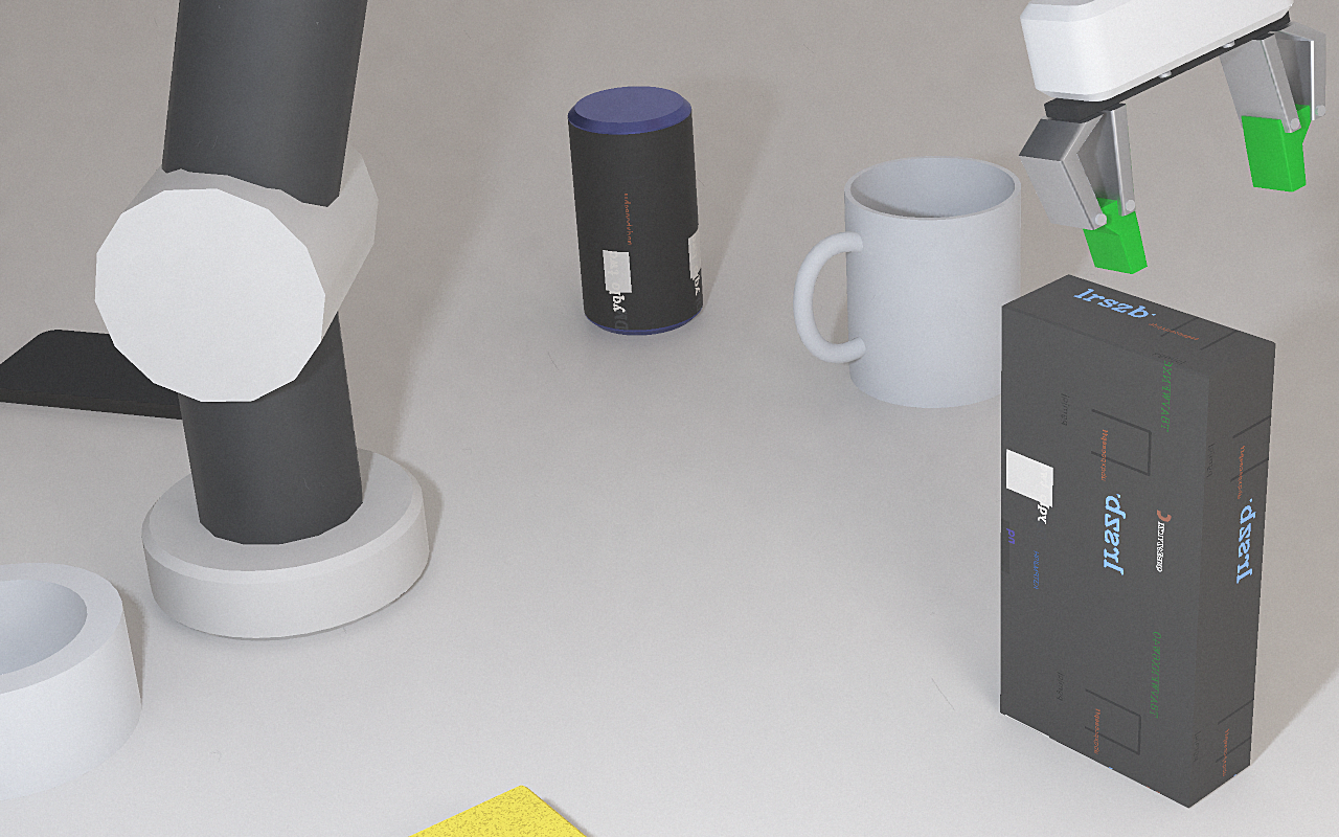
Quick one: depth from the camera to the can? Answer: 1.24 metres
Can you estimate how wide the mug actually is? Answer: 0.11 metres
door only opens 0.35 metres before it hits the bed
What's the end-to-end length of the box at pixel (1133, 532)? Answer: 0.18 metres
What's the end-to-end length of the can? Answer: 0.13 metres
